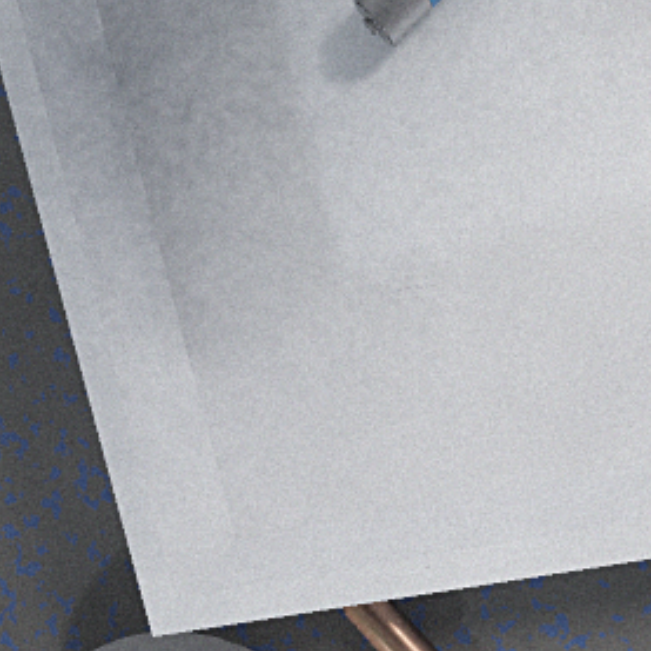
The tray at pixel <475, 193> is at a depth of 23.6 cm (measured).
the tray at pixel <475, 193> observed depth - 23.6 cm
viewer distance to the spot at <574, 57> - 23.1 cm
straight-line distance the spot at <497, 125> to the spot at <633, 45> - 3.7 cm
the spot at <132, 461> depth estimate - 20 cm
